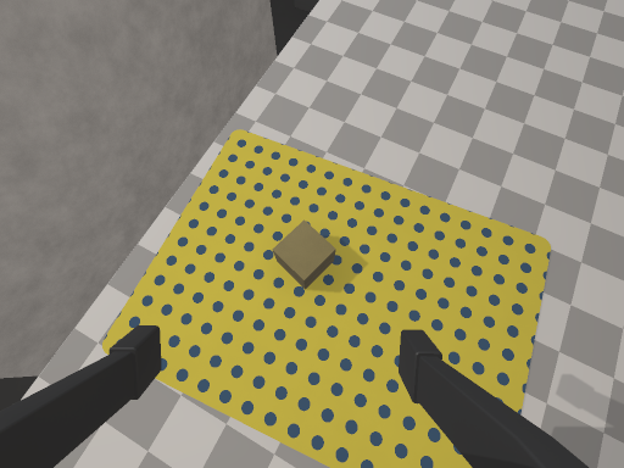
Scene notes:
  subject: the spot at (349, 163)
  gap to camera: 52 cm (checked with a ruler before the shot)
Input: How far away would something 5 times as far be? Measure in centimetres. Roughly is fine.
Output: 260 cm
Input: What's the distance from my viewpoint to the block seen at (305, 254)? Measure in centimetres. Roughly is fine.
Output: approx. 41 cm
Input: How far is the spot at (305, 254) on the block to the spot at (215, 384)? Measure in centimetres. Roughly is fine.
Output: approx. 20 cm
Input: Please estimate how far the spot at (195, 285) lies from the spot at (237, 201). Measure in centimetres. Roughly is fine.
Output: approx. 14 cm
